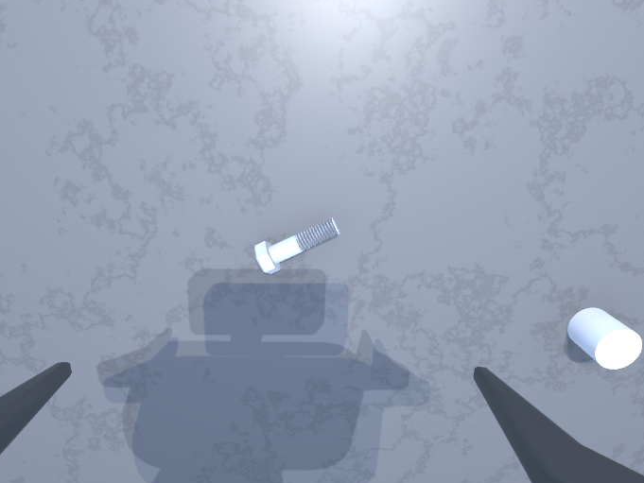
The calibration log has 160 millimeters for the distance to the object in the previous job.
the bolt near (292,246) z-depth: 202 millimeters
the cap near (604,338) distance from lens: 209 millimeters
